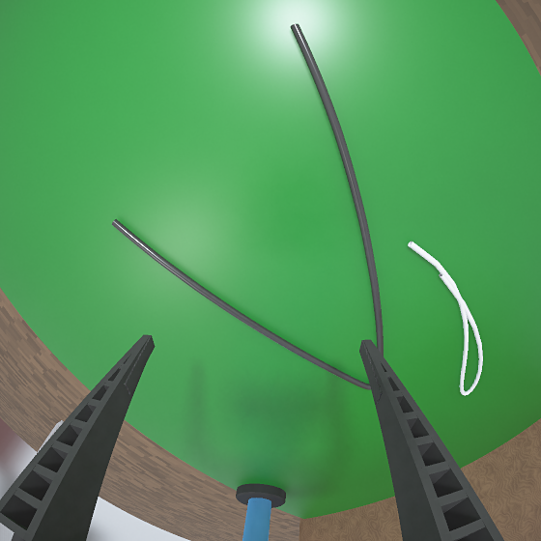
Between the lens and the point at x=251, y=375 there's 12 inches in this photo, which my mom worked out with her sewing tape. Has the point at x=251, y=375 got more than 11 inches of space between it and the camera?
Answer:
yep
